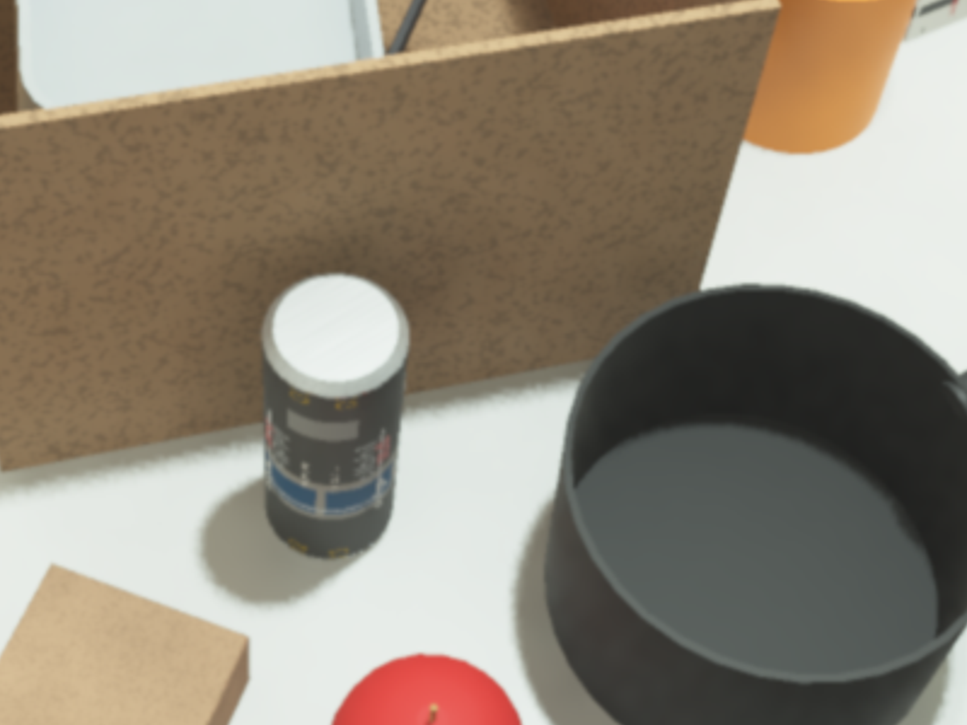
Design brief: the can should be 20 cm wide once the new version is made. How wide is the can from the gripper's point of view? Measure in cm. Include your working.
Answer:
Depth ≈ 76.4 cm
Endpoints: (264, 416), (400, 416)
Apparent size = 400 - 264 = 136 px
Focal length ≈ 2070 px
Actual size = depth * apparent size / focal length = 76.4 * 136 / 2070 = 5.0 cm
